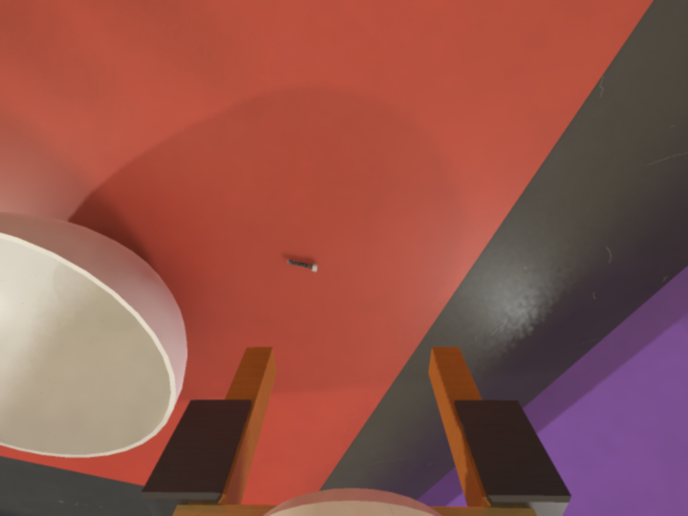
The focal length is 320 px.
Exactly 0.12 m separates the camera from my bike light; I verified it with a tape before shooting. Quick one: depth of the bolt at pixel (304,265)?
0.234 m
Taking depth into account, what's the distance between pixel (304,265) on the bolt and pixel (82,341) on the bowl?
0.2 m
